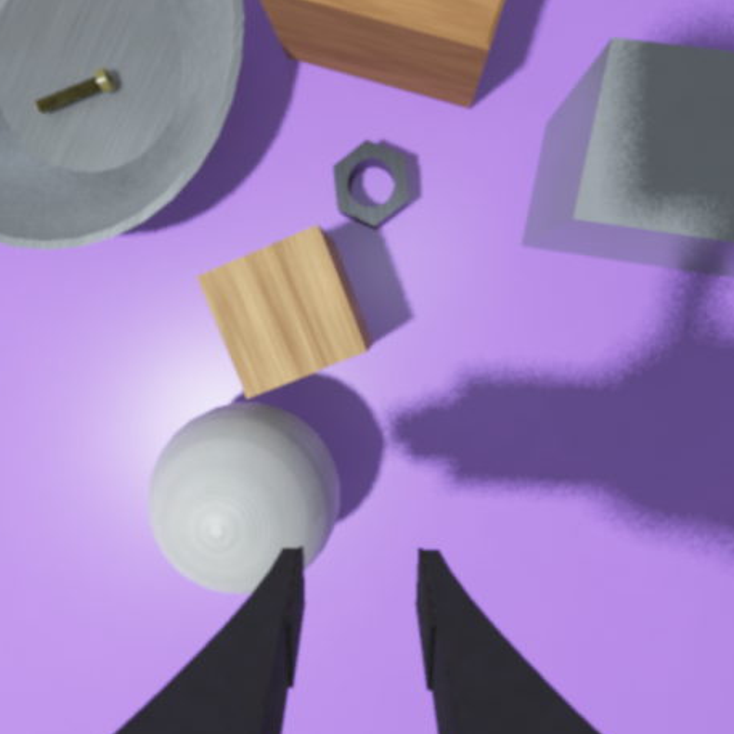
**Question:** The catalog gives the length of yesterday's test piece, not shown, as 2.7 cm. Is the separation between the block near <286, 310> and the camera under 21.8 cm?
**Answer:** yes

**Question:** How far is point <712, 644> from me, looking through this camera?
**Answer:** around 22.7 cm

